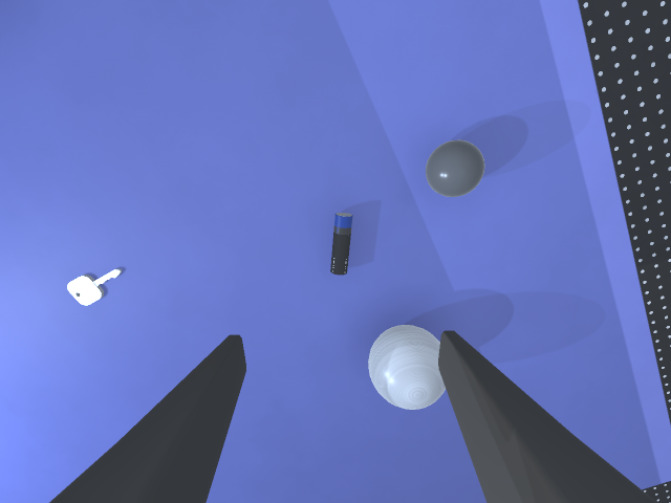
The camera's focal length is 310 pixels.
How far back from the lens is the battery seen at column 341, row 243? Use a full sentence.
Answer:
The camera is separated from the battery seen at column 341, row 243 by 24.7 centimetres.
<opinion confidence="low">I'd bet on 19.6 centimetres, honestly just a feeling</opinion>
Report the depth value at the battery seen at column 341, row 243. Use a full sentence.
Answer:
The camera sees the battery seen at column 341, row 243 at a depth of 24.7 centimetres.
